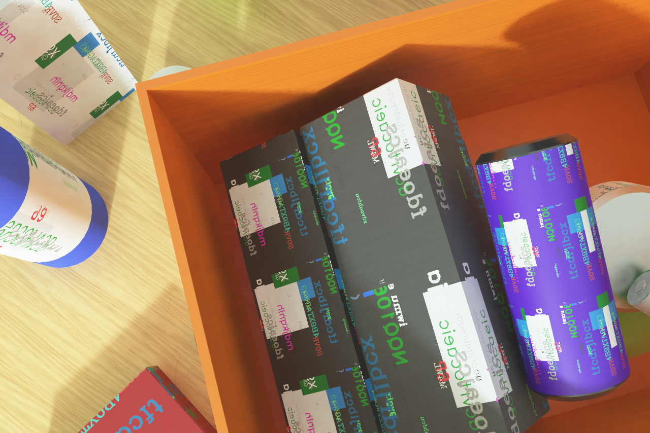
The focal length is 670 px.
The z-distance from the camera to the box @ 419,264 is 36.1 cm.
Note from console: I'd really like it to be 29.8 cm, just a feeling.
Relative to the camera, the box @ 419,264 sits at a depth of 36.1 cm.
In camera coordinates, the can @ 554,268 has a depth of 33.4 cm.
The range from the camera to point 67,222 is 47.7 cm.
